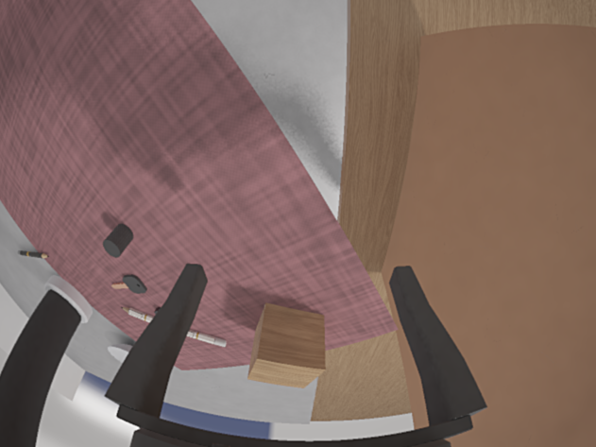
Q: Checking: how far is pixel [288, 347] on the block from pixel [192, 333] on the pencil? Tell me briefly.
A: Around 13.8 centimetres.
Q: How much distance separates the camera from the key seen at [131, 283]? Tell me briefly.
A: 21.7 centimetres, roughly.
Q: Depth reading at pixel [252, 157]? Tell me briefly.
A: I'd say 14.3 centimetres.
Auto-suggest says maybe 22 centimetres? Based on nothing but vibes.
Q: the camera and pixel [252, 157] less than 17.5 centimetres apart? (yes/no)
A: Yes.
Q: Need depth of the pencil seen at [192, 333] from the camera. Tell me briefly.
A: It's 25.9 centimetres away.
